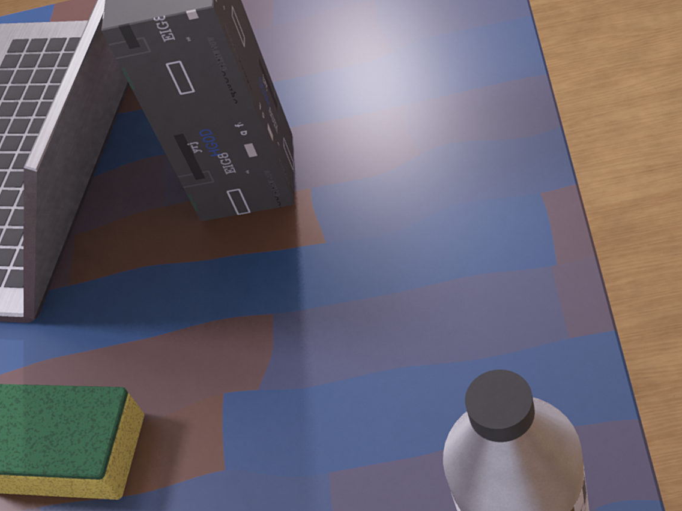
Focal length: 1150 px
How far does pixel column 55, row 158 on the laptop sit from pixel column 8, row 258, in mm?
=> Roughly 171 millimetres.
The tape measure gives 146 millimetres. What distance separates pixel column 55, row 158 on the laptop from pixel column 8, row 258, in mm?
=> I'll go with the given 146 millimetres.
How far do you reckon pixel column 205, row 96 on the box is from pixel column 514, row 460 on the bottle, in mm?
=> 302 millimetres
